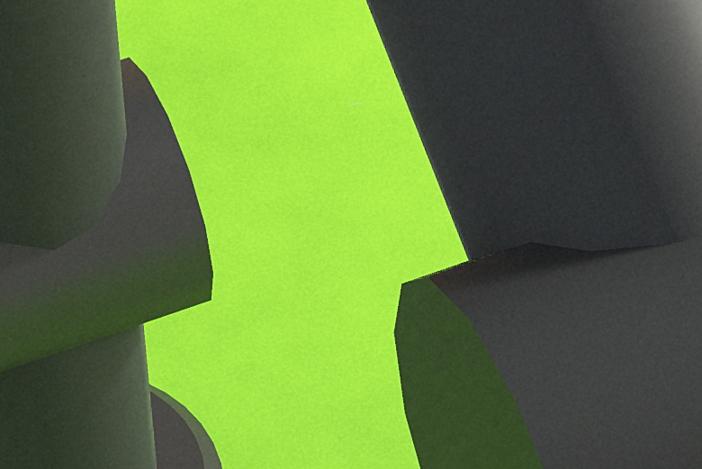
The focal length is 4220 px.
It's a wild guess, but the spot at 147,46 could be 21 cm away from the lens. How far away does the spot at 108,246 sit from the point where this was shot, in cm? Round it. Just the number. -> 83
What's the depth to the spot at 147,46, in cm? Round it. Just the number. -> 105
